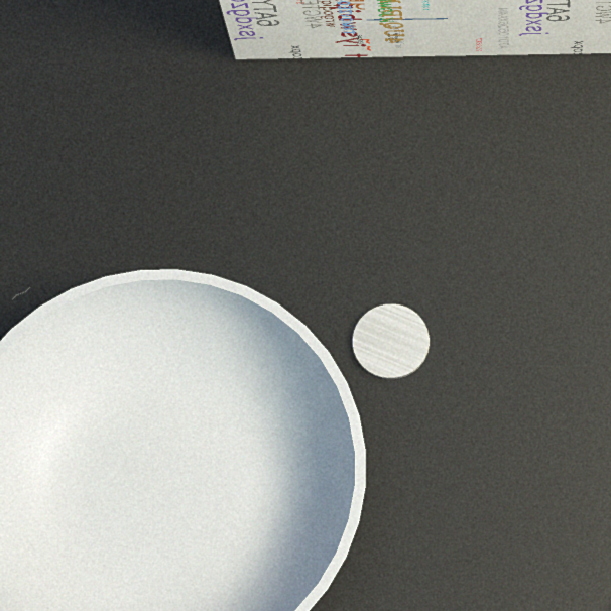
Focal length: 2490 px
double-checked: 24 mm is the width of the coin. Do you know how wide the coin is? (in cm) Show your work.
Real size = 2.4 cm (as stated)
Answer: 2.4 cm
